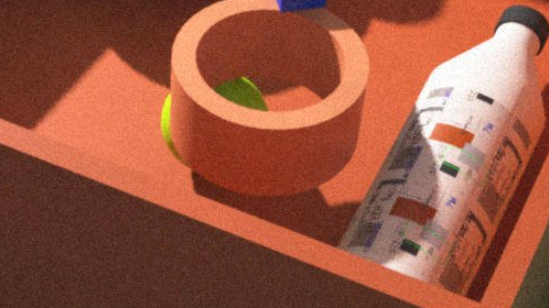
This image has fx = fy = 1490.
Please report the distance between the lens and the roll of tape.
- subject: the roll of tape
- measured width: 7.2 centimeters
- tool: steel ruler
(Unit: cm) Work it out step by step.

Physical span ≈ 7.2 cm (as stated)
Endpoints: (171, 80), (362, 111)
Span in pixels = √((362 − 171)² + (111 − 80)²) = 193 px
Distance from the camera = focal length × physical span / span in pixels = 1490 × 7.2 / 193 = 55.6 cm
